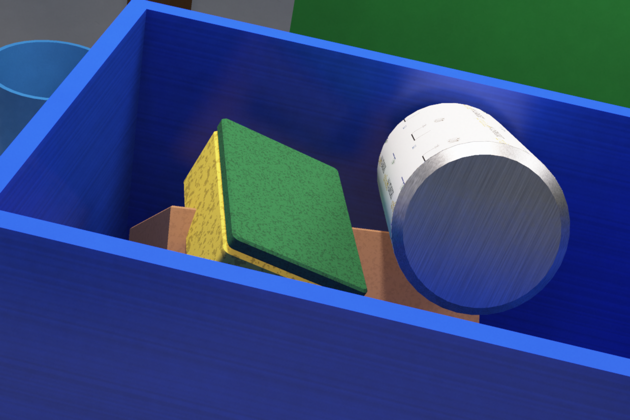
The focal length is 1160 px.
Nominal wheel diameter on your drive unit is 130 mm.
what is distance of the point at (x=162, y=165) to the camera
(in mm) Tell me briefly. Approximately 585 mm.
